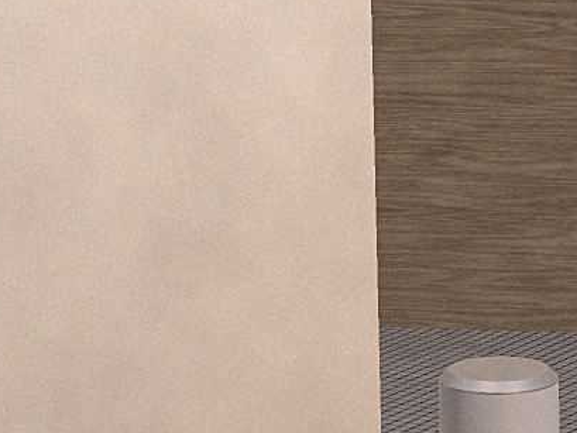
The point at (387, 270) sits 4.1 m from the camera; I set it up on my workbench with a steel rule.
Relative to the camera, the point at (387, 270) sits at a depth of 4.1 m.
